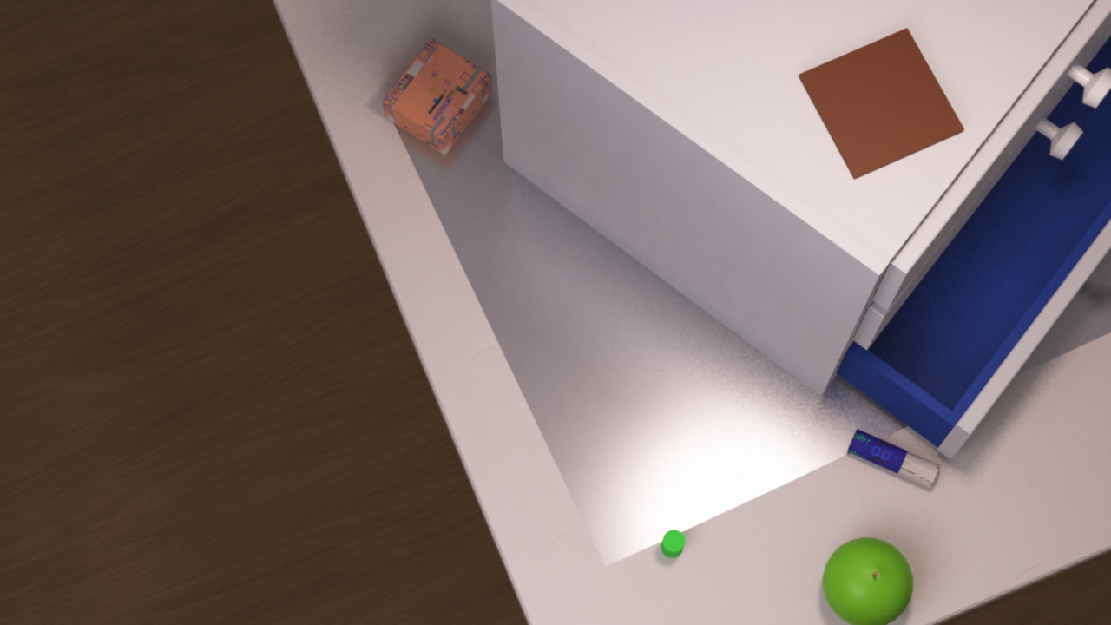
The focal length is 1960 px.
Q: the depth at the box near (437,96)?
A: 1.49m
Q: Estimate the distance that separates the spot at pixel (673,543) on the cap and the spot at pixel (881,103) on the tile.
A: 0.36m
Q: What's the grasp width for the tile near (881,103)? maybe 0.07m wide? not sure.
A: 0.08m
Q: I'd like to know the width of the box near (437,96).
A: 0.06m
